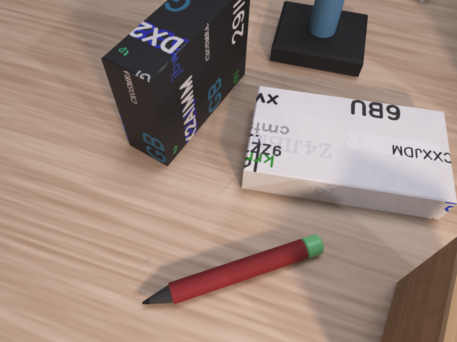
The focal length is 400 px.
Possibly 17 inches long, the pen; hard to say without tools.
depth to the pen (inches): 7.5
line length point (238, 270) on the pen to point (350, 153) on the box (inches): 3.4
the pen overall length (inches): 3.6
